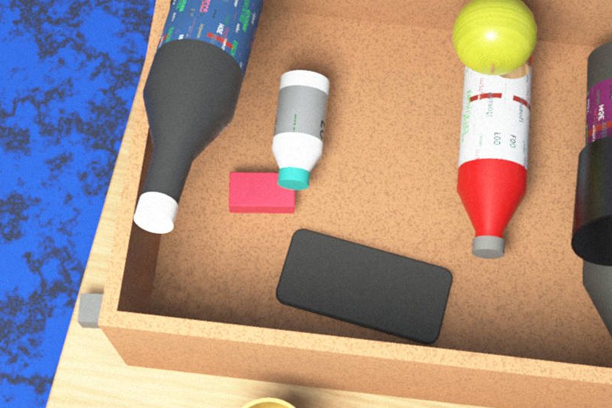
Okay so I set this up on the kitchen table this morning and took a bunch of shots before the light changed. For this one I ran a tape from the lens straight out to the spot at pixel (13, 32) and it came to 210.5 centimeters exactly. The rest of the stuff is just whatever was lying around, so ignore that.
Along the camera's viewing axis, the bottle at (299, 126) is 96.1 centimeters out.
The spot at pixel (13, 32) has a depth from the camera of 210.5 centimeters.
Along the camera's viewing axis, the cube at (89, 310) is 93.6 centimeters out.
